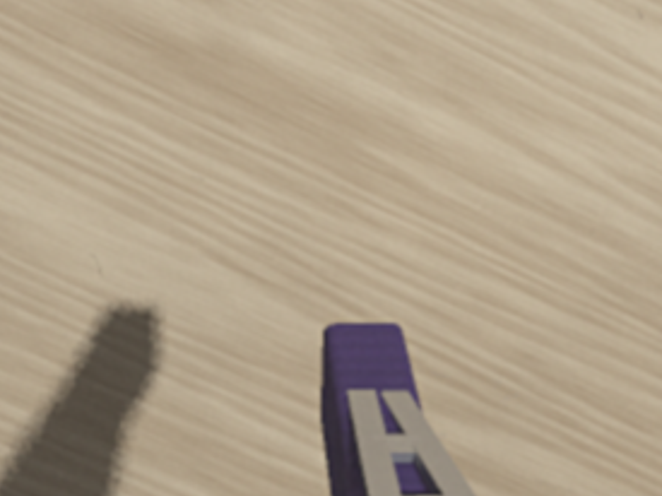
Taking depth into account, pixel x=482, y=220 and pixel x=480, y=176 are 0.9cm apart.
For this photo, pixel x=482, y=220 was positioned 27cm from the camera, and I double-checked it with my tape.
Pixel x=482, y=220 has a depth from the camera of 27cm.
